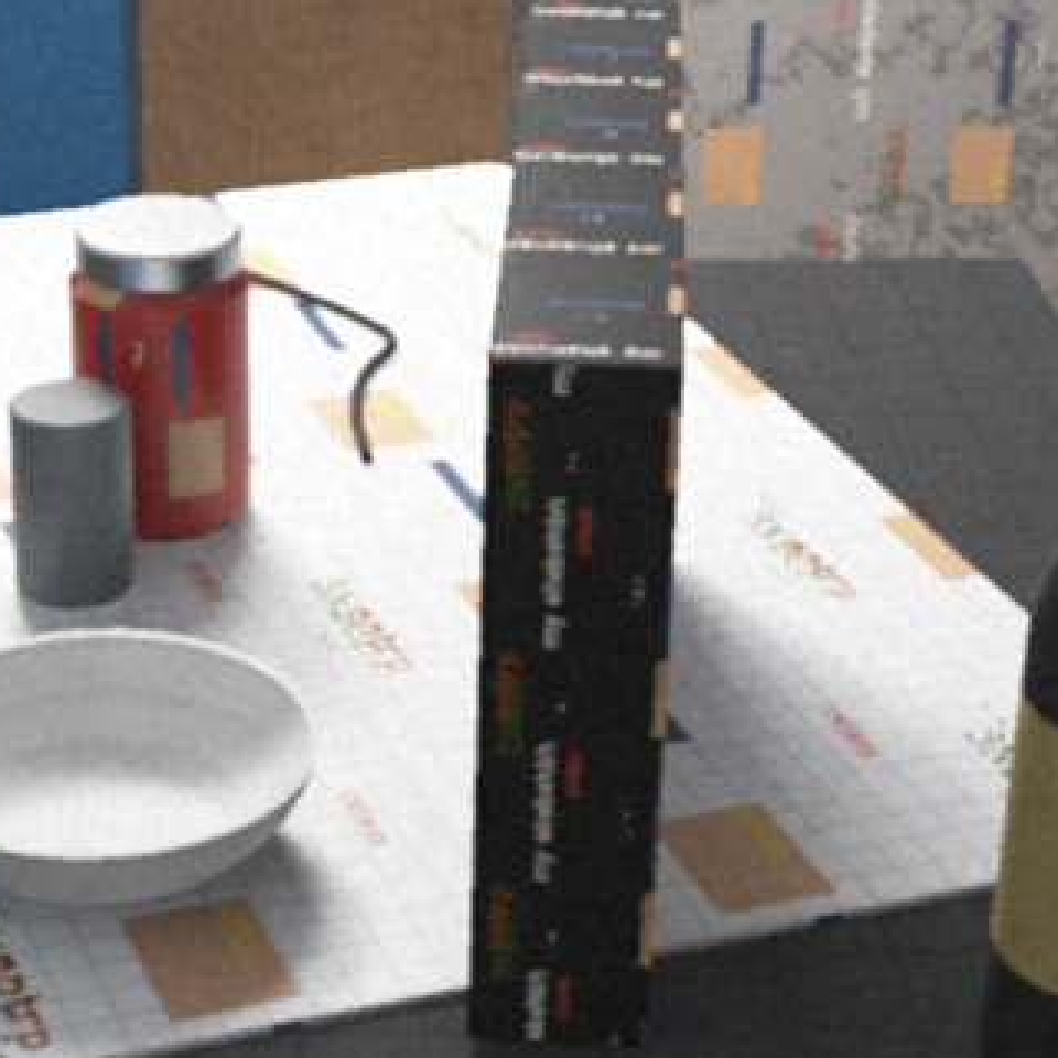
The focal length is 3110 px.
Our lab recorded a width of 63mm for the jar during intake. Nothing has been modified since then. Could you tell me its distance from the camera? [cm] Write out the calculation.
Physical size ≈ 6.3 cm, as given
Opposite edges: (71, 370), (249, 370)
Size in the image = 249 - 71 = 178 px
Depth = focal length · physical size / size in the image = 3110 · 6.3 / 178 = 110.1 cm
